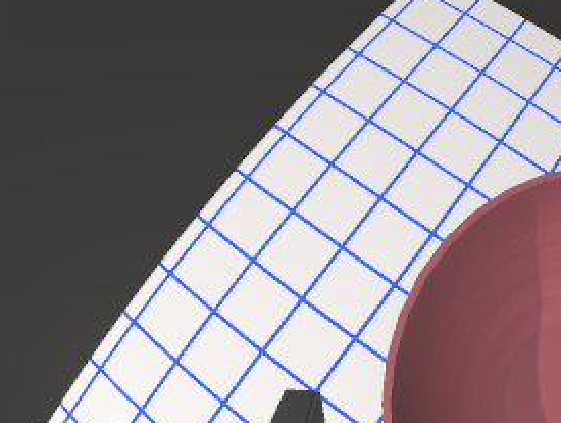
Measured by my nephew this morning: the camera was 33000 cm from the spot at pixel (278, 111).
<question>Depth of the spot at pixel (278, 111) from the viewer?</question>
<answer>About 138.1 cm, going by the photo. Is 33000 cm a typo?</answer>
